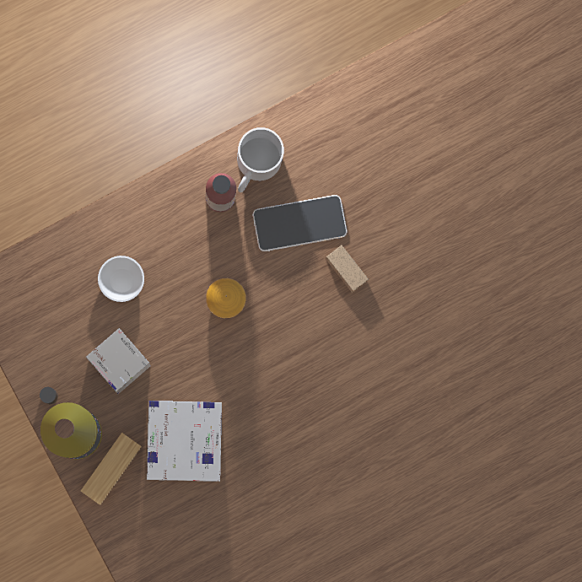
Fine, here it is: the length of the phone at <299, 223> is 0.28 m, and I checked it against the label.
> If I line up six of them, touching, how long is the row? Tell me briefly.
That would be 1.68 m.
